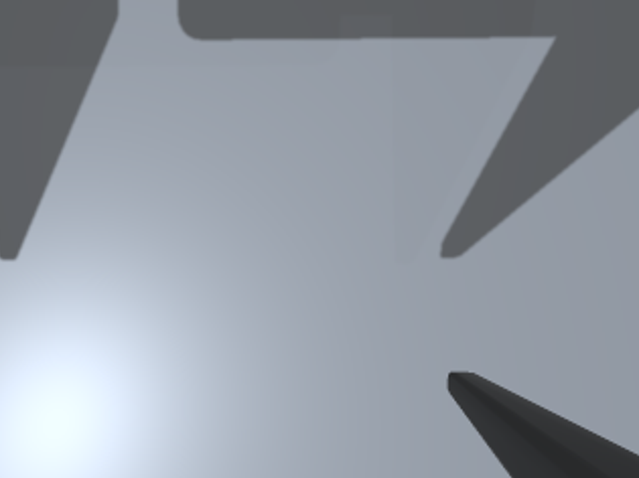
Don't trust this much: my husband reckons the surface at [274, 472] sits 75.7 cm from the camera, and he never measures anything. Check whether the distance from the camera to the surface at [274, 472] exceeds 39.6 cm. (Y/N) N
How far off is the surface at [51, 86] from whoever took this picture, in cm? The surface at [51, 86] sits 13.5 cm from the camera.
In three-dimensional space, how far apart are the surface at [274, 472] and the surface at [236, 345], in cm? Straight-line distance, the surface at [274, 472] to the surface at [236, 345]: 4 cm.
